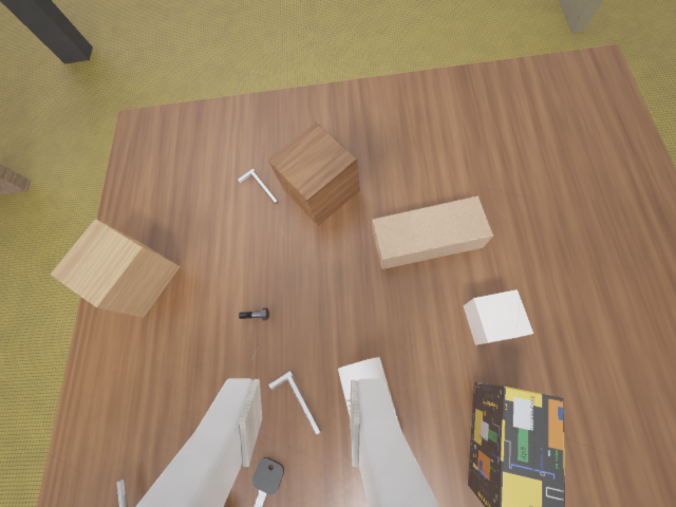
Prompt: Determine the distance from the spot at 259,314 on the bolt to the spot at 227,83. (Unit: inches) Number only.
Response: 55.3

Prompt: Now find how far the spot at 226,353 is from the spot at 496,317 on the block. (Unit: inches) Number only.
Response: 8.6

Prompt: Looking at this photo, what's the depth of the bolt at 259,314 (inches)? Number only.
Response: 11.2

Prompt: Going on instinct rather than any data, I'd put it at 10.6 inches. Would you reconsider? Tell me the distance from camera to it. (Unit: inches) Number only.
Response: 11.2

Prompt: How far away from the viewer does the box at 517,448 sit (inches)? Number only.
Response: 7.2

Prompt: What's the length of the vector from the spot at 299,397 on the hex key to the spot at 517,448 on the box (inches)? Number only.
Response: 5.9

